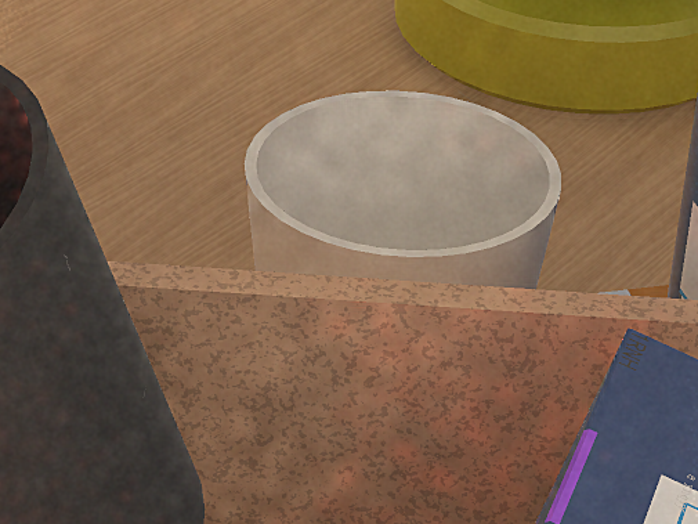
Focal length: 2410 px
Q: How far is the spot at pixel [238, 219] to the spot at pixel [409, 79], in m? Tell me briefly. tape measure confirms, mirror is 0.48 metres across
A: Roughly 0.114 metres in a straight line.
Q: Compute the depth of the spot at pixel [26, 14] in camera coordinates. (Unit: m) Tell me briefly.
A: About 0.895 metres from the camera.
